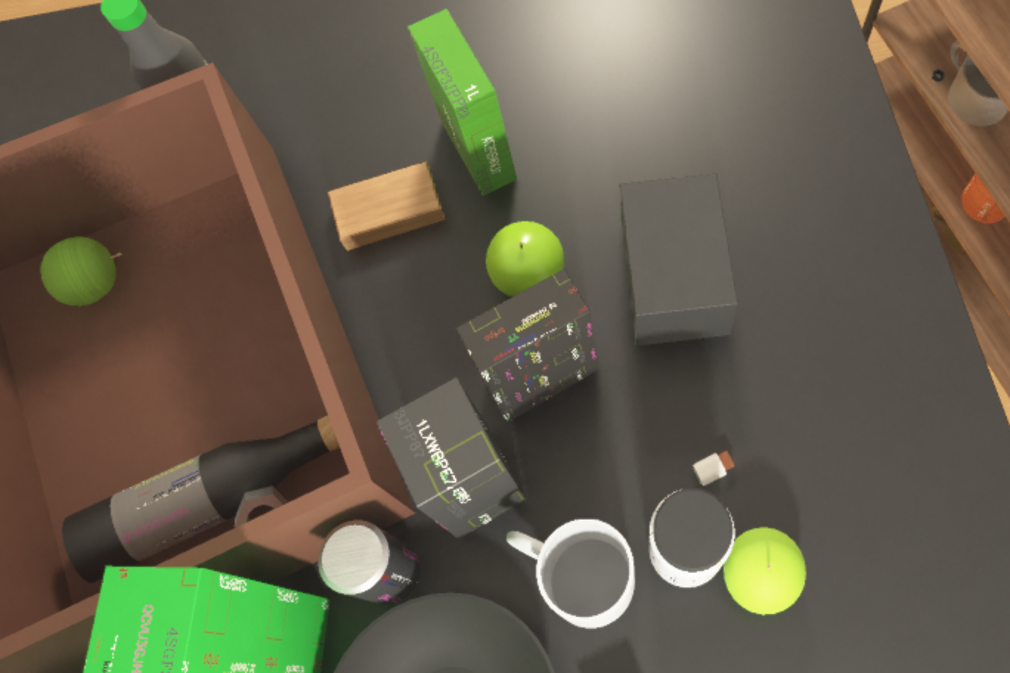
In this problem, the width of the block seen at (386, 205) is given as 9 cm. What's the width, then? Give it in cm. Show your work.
Real span = 9.0 cm (from the question)
Answer: 9.0 cm
